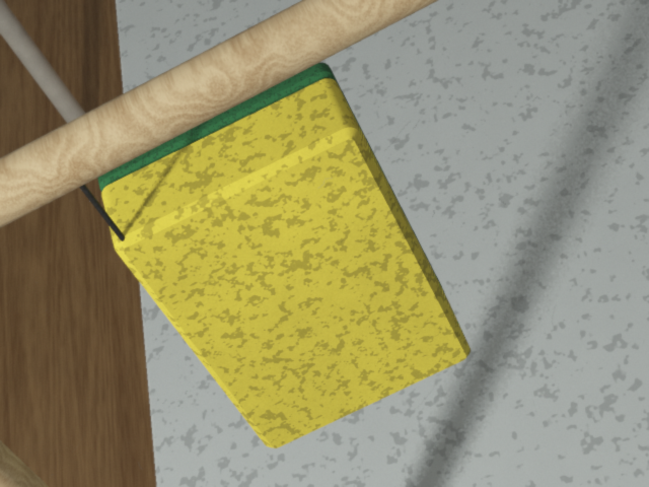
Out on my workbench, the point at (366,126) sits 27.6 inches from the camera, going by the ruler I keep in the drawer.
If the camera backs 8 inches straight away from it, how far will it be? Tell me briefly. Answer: Going by the figure you gave, it's 35.6 inches.
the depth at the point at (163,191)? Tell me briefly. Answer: Depth: 12.9 inches.
